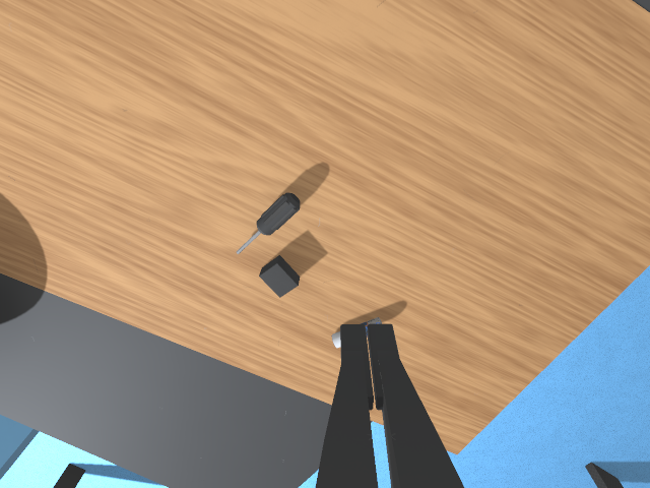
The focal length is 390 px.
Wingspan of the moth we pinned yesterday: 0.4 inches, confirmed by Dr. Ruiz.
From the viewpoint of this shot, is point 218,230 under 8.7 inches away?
No.
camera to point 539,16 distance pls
About 10.6 inches.
